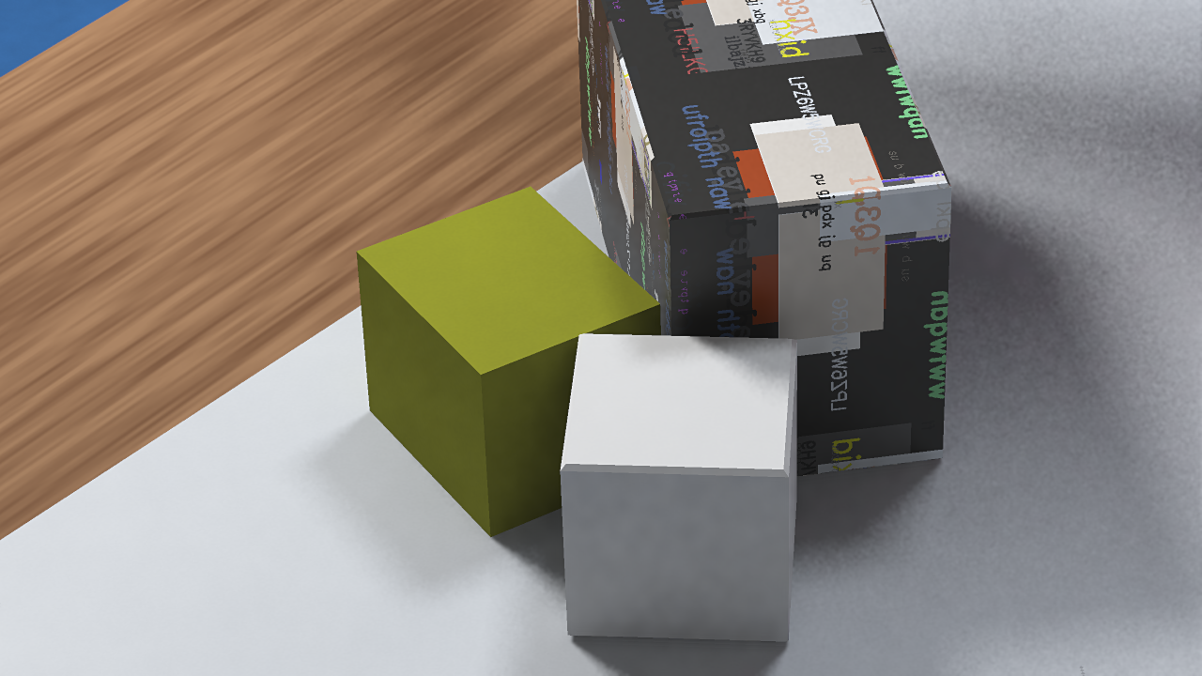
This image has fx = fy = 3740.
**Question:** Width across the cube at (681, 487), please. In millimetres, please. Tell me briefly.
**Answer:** Edge to edge, the cube at (681, 487) spans 49 millimetres.

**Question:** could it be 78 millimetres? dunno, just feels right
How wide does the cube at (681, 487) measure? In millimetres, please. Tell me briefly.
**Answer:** The span of the cube at (681, 487) from edge to edge is 49 millimetres.

